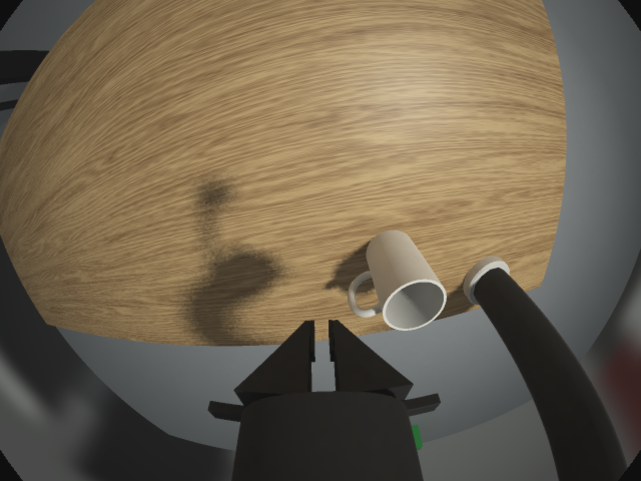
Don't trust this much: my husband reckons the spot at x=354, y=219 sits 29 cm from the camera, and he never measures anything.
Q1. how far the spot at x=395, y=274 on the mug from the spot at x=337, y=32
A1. ~27.5 cm.

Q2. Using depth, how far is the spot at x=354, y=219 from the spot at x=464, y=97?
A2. ~21.9 cm.

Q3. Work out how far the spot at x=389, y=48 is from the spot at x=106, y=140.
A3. ~42 cm.

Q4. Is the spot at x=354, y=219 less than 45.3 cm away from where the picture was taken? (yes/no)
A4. Yes.

